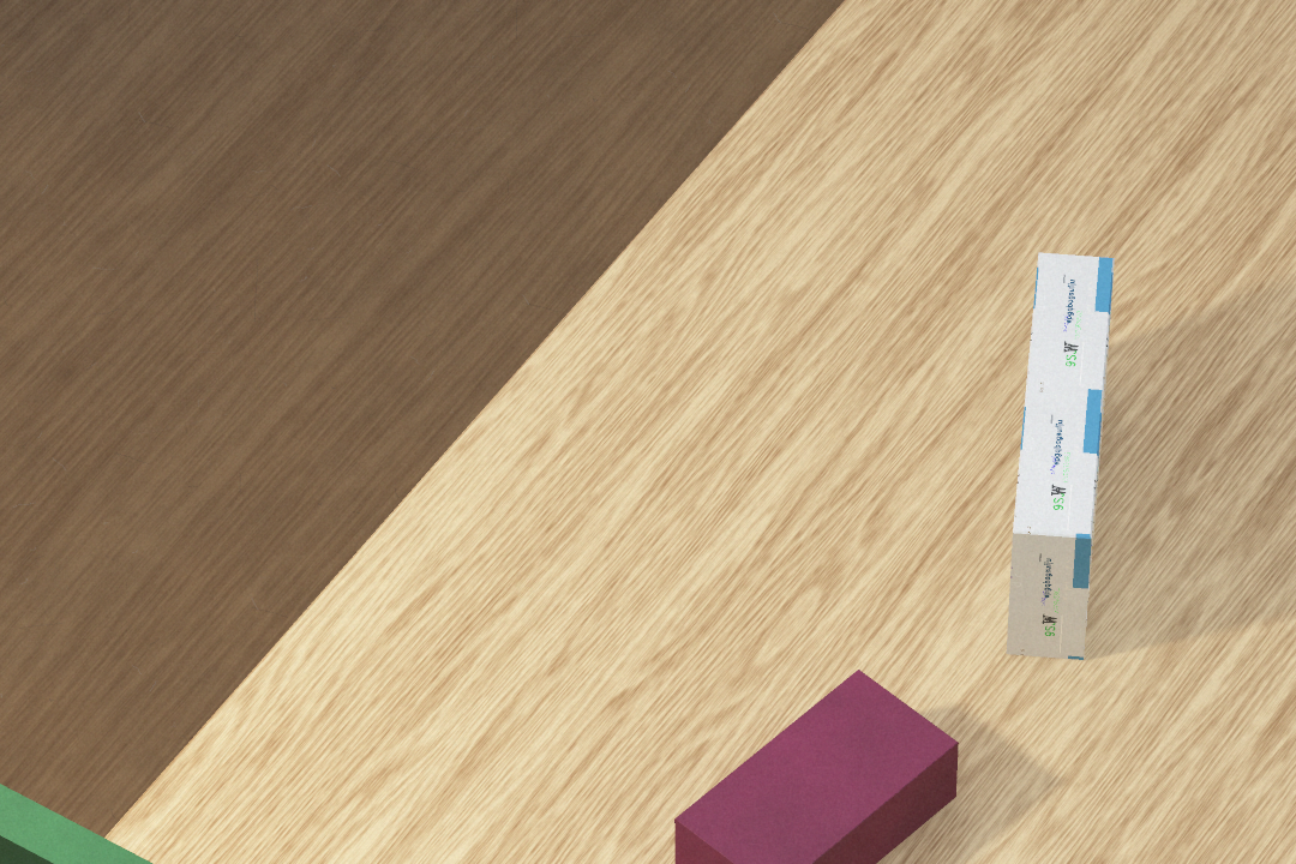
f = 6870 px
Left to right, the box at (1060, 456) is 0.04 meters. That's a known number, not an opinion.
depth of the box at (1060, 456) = 3.47 meters
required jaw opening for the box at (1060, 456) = 0.04 meters
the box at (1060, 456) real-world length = 0.21 meters
